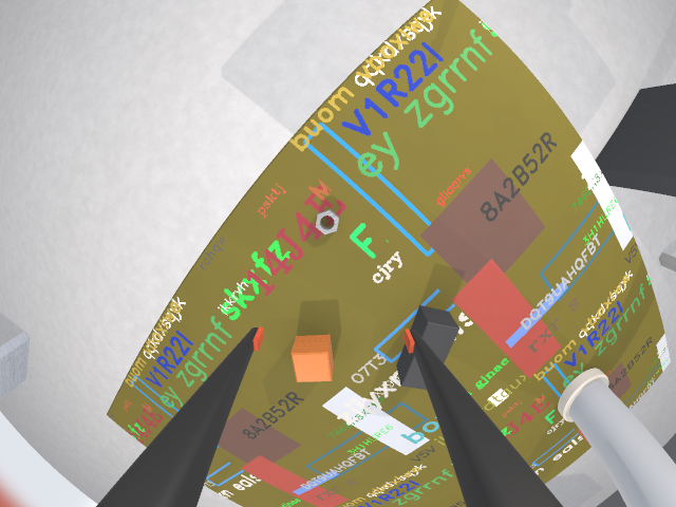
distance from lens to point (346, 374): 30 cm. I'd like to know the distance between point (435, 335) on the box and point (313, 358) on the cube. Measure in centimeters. about 10.6 centimeters
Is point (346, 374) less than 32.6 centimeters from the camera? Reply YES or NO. YES
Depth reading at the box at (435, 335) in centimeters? about 24.7 centimeters
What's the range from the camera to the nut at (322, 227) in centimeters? about 25.4 centimeters
